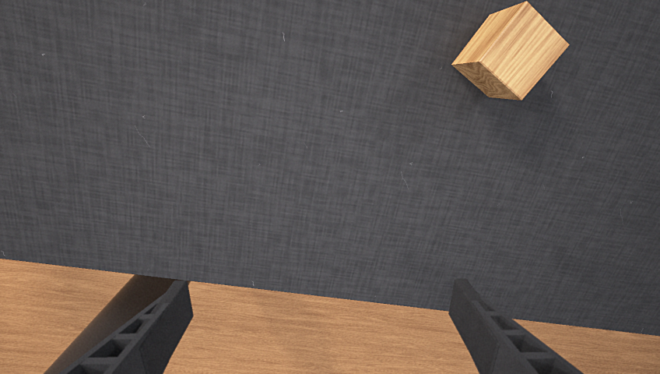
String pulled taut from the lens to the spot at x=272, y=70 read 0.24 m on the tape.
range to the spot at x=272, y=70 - 0.24 m.
